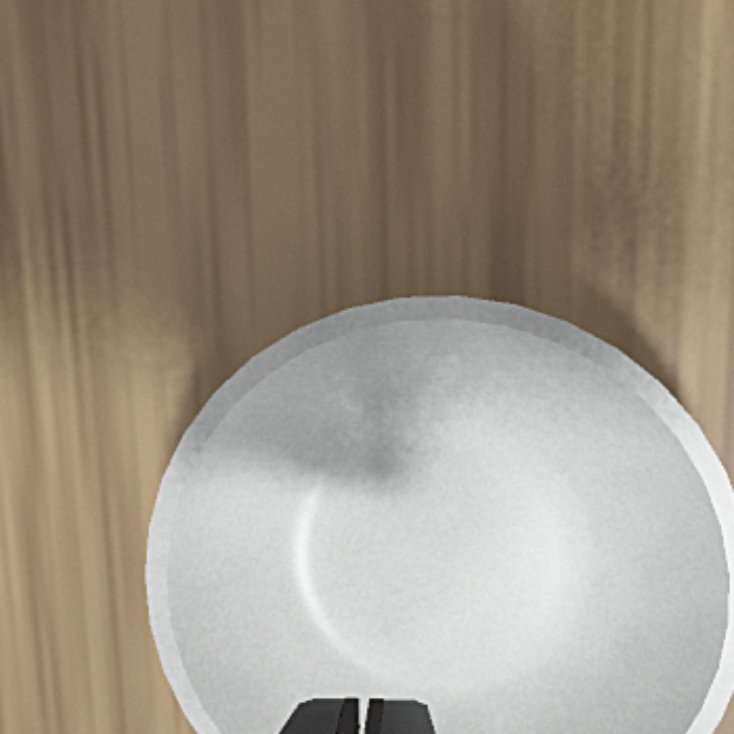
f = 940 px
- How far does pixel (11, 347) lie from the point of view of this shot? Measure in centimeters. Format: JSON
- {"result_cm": 15.3}
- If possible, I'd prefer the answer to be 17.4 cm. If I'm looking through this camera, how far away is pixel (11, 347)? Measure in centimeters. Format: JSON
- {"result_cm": 15.3}
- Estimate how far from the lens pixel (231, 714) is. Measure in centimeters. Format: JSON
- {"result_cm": 13.9}
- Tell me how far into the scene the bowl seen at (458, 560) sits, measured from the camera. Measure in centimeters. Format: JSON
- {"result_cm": 14.3}
